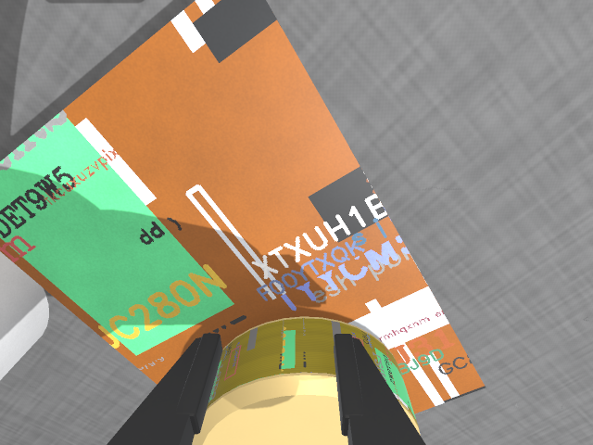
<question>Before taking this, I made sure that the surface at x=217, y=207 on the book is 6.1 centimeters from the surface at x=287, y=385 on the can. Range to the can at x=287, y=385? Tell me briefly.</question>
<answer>It's 10.4 centimeters away.</answer>
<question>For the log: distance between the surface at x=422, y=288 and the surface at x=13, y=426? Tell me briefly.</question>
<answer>Straight line: 25.8 centimeters.</answer>
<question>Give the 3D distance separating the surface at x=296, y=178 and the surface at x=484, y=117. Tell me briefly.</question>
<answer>It comes to 7.6 centimeters.</answer>
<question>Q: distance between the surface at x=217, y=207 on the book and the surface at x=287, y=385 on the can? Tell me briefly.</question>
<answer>It's 6.1 centimeters, as stated.</answer>
